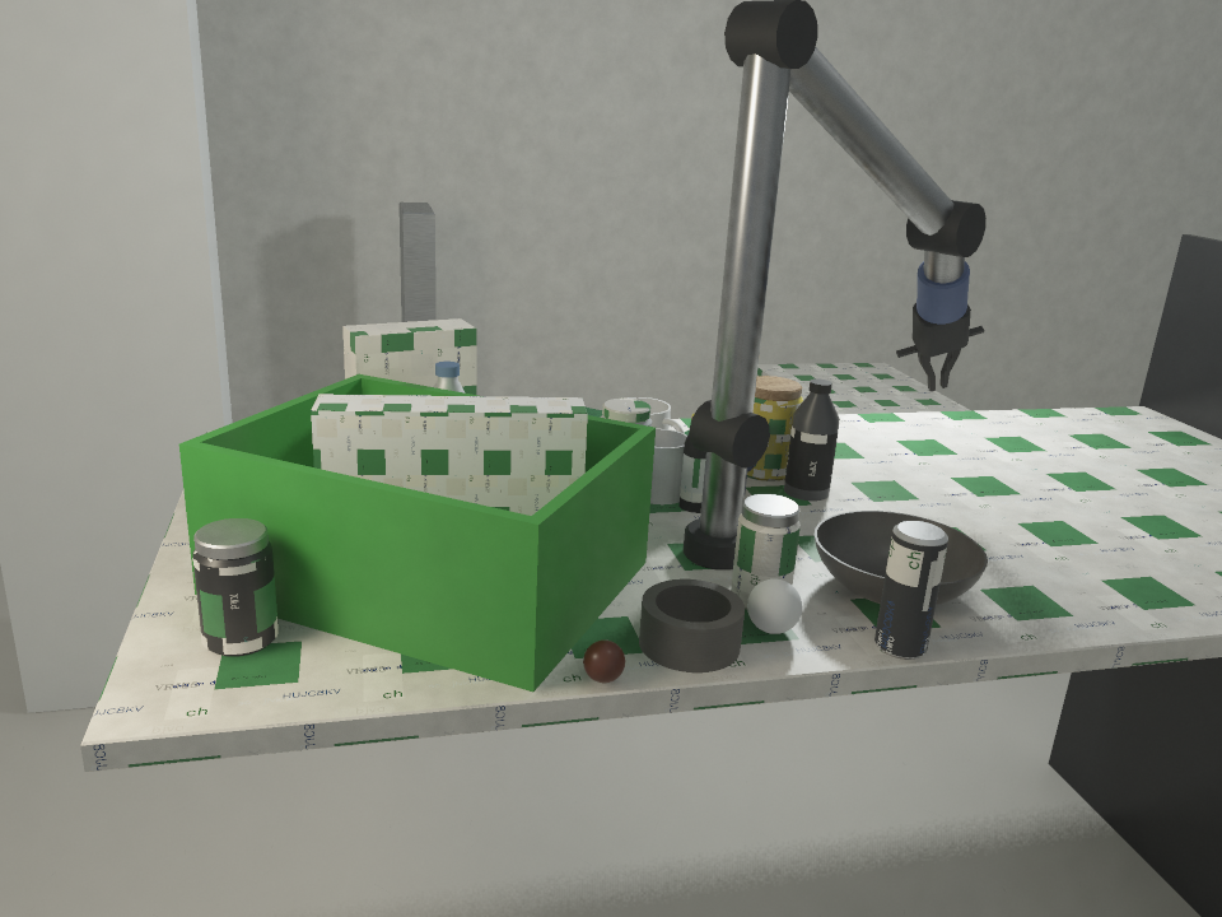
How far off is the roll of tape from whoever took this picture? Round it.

I'd say 95 cm.

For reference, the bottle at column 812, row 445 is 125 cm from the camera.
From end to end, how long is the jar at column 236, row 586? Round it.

12 cm.

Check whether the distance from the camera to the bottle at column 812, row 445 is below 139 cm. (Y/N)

Y.

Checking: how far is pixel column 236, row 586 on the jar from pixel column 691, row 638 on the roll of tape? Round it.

39 cm

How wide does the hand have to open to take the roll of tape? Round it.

9 cm wide.

